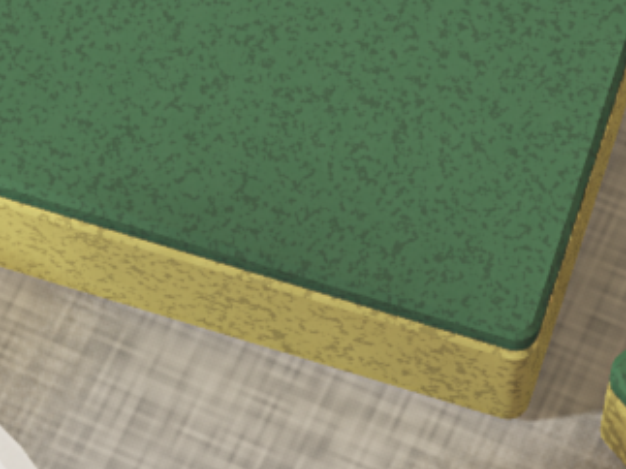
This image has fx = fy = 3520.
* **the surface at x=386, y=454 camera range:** 50 centimetres
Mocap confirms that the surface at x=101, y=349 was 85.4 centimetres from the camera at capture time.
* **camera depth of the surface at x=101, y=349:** 85.4 centimetres
